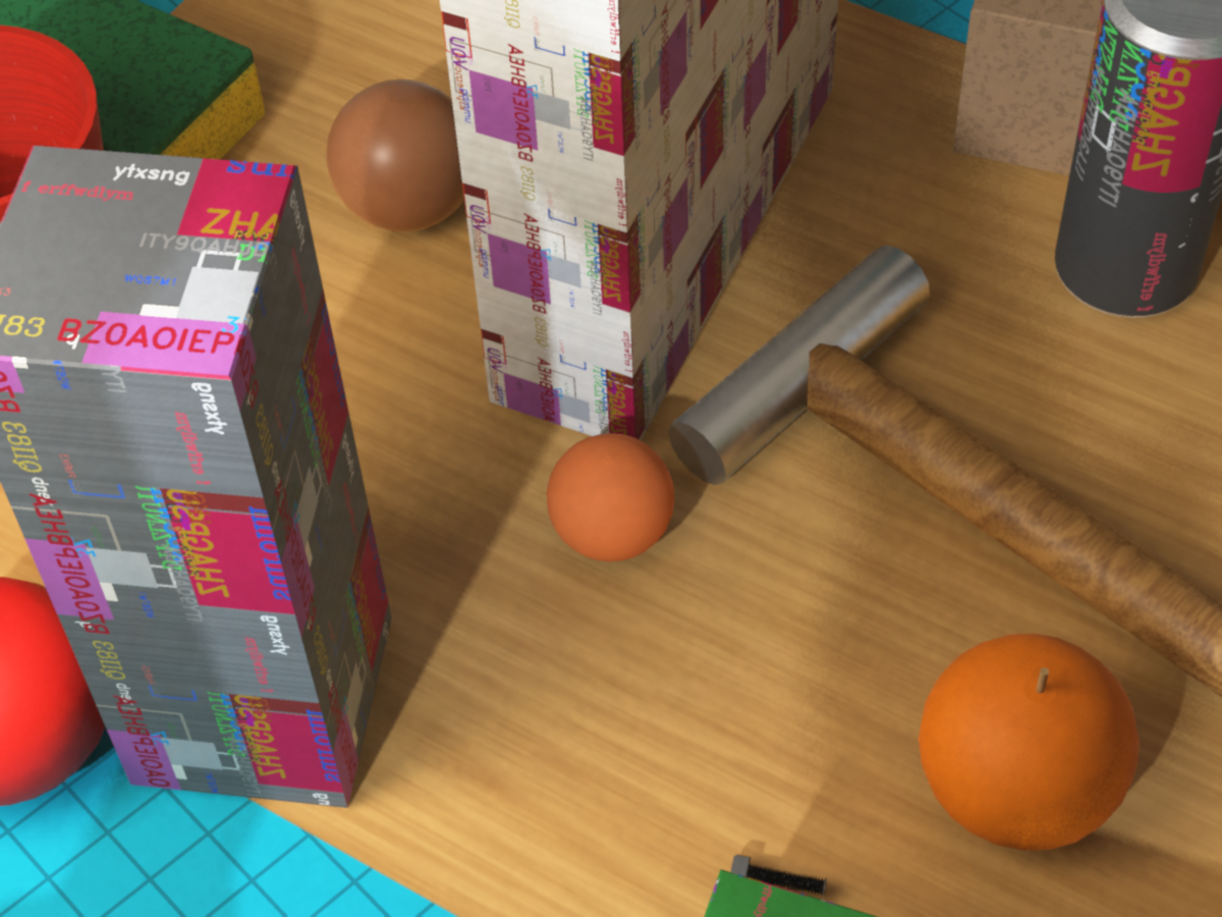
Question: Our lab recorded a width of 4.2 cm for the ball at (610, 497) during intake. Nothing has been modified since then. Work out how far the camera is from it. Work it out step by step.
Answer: Actual size ≈ 4.2 cm, as given
Opposite edges: (547, 497), (673, 497)
Size in pixels = 673 - 547 = 126 px
Focal length ≈ 2180 px
Depth = focal length · actual size / size in pixels = 2180 · 4.2 / 126 = 72.7 cm
